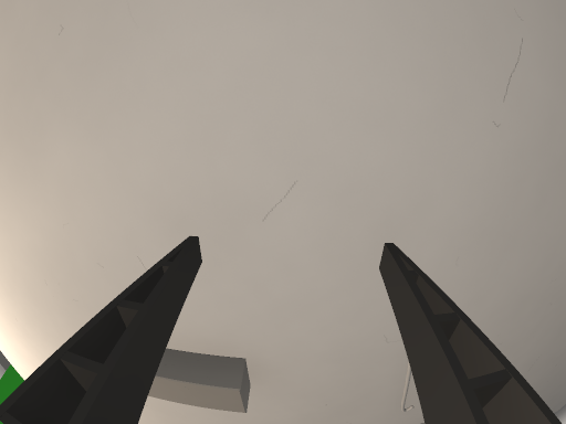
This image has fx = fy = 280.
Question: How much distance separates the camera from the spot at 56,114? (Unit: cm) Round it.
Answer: 11 cm

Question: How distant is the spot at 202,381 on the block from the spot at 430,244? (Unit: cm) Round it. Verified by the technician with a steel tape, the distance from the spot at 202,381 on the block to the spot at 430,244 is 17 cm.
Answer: 17 cm

